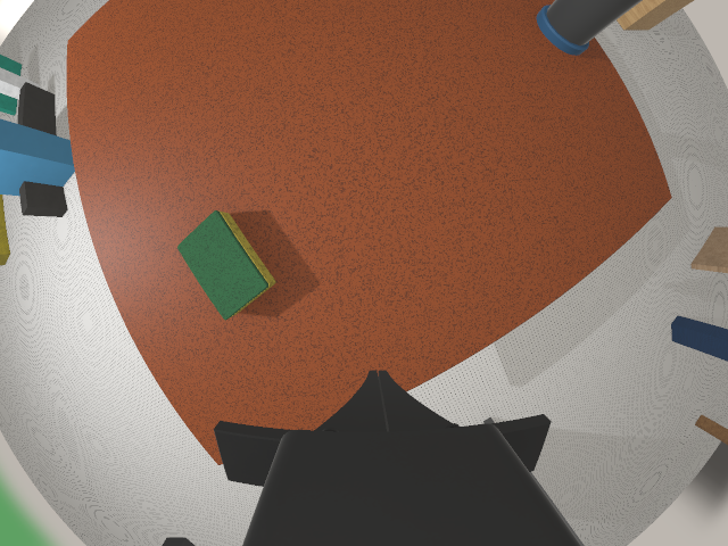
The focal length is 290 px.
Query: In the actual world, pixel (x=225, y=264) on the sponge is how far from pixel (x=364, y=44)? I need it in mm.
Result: 290
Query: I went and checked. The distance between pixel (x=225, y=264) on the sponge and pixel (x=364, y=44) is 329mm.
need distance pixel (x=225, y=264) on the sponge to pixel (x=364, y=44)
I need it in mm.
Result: 329
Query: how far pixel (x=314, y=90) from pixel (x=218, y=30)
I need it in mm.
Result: 210
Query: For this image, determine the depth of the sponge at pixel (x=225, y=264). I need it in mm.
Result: 297
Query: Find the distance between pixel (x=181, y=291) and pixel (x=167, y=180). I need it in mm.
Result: 151
